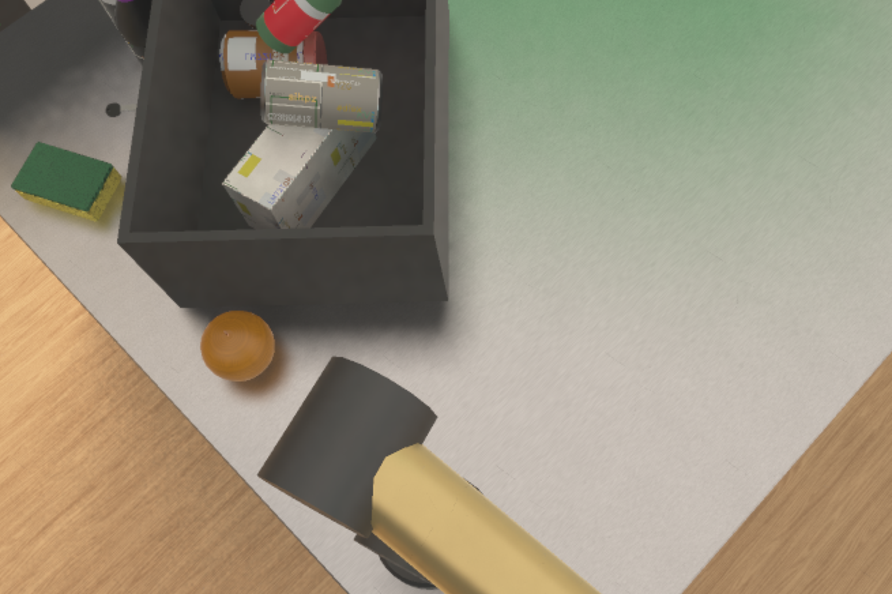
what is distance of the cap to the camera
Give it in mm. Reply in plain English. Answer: The distance from the camera to the cap is 1065 mm.
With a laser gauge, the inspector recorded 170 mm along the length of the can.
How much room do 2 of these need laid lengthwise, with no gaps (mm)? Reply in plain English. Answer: Going by the figure you gave, it's 340 mm.
